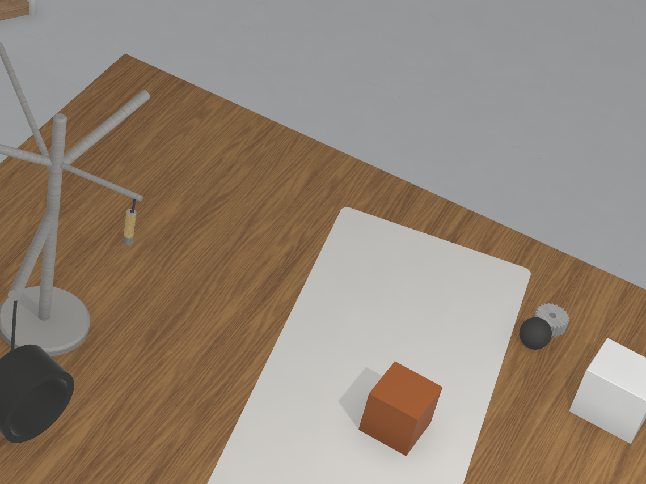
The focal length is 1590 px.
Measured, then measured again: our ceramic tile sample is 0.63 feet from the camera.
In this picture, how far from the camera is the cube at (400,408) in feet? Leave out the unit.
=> 5.8
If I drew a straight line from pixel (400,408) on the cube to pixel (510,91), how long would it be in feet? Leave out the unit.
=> 6.7
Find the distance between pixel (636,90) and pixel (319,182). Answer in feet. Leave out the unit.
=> 6.1
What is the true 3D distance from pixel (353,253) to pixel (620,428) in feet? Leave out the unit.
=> 1.3
